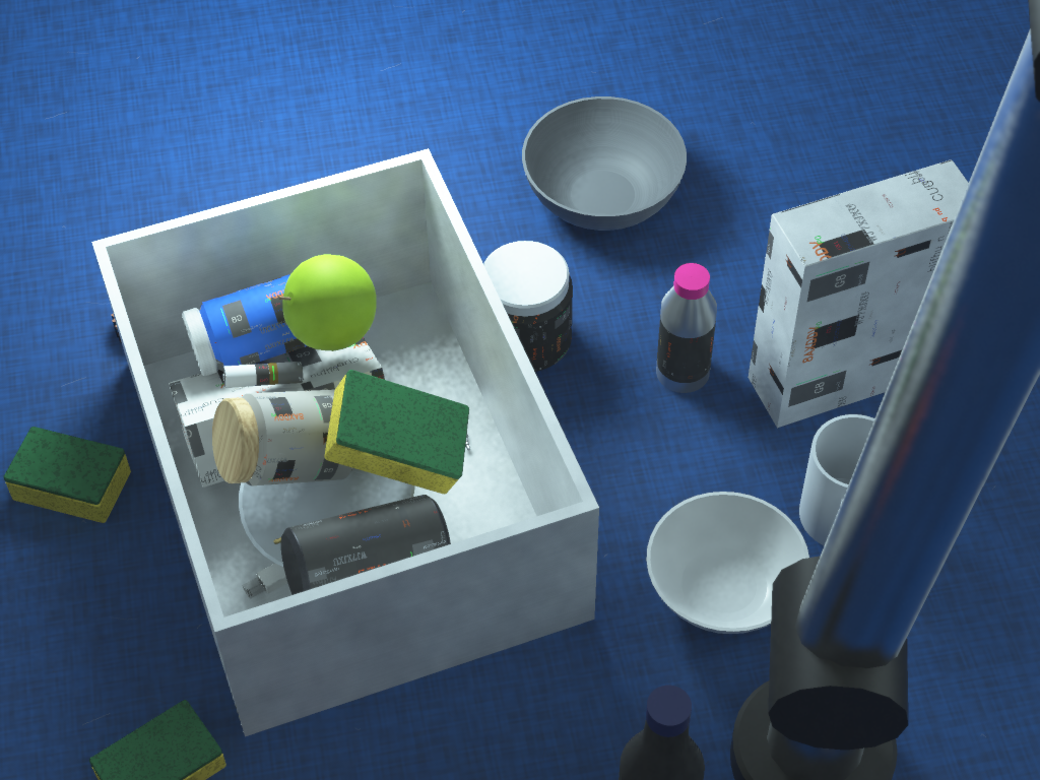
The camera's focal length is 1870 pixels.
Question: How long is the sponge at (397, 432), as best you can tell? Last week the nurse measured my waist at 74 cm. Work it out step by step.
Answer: Depth ≈ 149.6 cm
Endpoints: (331, 412), (464, 451)
Size in pixels = sqrt((464 - 331)^2 + (451 - 412)^2) = 139 px
True size = depth * size in pixels / focal length = 149.6 * 139 / 1870 = 11.1 cm
